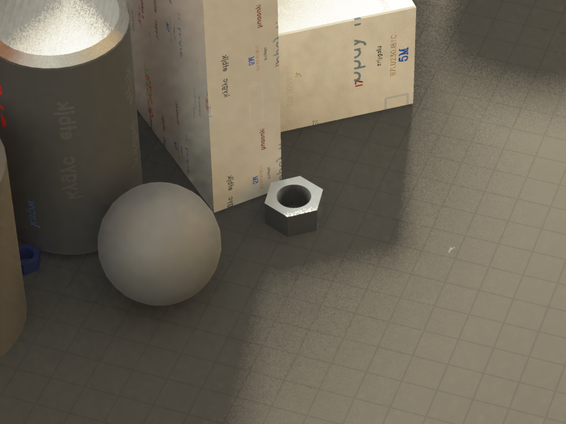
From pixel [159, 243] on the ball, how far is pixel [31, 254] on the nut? 8.9 cm
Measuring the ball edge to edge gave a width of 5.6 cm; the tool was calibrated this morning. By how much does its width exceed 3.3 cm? 2.3 cm
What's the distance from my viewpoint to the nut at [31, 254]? 104.3 cm
